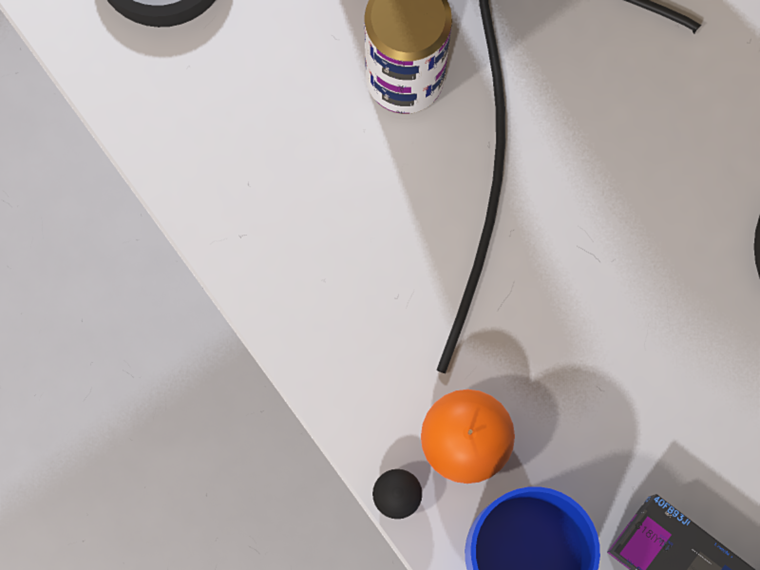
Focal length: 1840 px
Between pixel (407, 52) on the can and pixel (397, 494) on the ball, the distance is 27.8 cm.
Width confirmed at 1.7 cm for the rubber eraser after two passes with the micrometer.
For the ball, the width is 3.1 cm.
